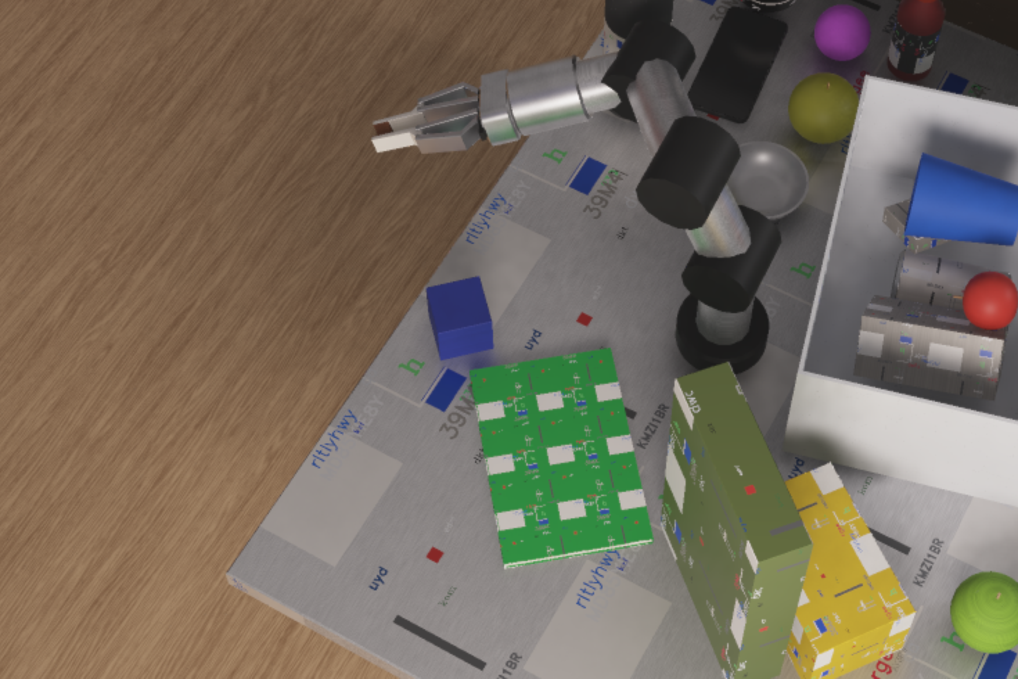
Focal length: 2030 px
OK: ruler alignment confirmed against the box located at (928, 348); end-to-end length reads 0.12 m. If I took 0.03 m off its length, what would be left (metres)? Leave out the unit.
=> 0.09
